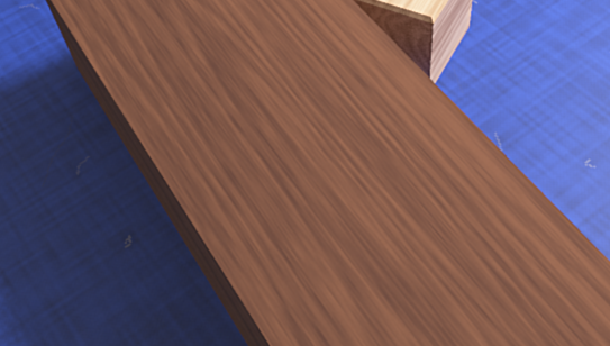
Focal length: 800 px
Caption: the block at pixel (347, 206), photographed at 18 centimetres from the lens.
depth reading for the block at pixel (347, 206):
18 centimetres.
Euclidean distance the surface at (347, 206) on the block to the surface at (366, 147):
1.7 centimetres.
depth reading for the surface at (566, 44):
26.2 centimetres.
